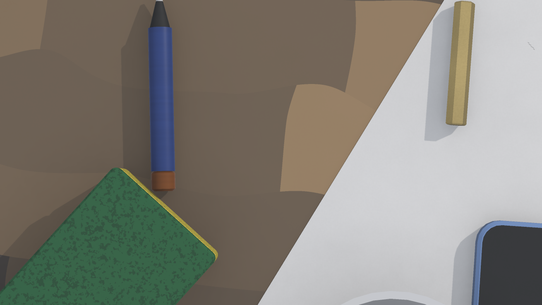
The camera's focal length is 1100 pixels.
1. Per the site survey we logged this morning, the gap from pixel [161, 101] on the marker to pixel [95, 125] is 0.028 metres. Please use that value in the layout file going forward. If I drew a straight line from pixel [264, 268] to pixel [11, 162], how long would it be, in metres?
0.101
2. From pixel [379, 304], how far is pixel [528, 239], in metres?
0.065
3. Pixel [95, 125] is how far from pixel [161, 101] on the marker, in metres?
0.028
